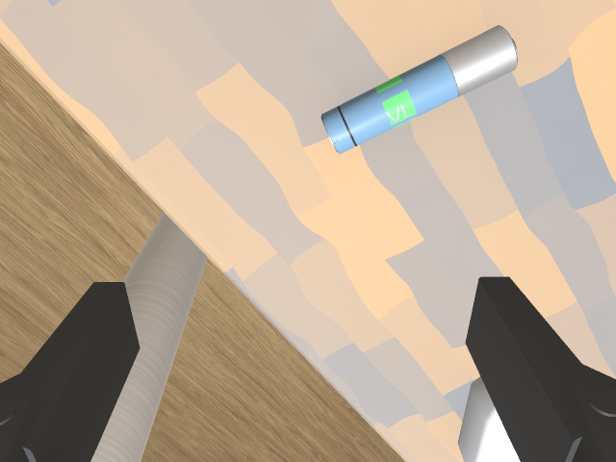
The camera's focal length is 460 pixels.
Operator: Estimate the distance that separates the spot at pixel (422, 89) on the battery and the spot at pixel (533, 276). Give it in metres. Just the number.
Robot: 0.072
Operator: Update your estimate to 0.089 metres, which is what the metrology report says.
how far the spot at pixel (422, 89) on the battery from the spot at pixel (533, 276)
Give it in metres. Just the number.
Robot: 0.089
